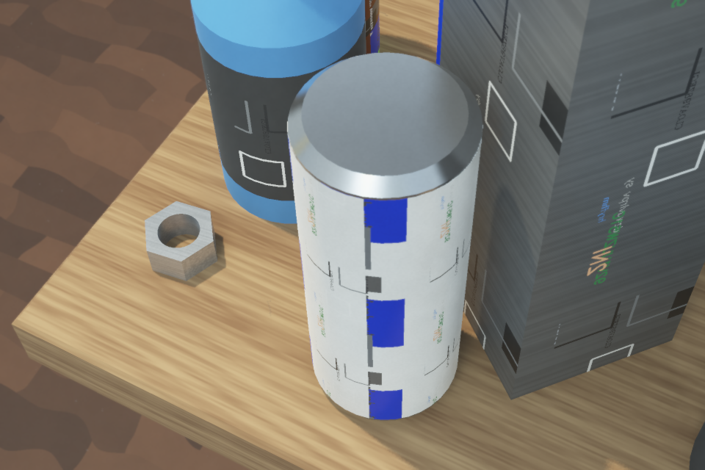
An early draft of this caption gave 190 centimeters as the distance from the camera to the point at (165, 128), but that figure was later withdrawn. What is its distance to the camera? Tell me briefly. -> 144 centimeters.
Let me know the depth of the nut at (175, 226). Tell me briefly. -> Estimated at 43 centimeters.
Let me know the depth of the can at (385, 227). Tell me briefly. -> Close to 29 centimeters.
